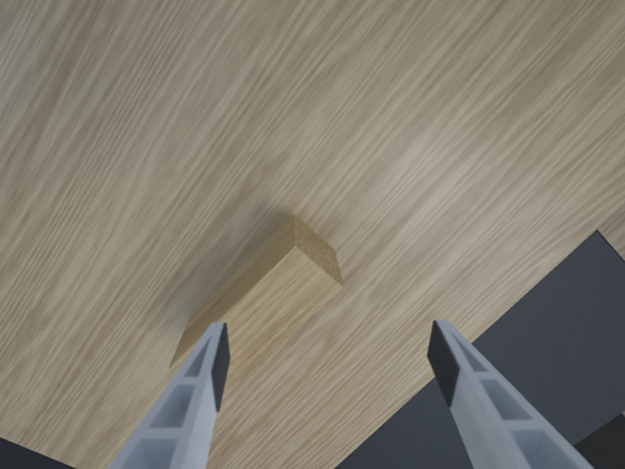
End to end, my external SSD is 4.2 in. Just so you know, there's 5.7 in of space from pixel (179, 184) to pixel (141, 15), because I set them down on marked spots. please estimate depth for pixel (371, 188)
15.3 in

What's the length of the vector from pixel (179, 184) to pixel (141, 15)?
5.7 in

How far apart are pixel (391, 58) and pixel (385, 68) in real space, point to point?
0.3 in

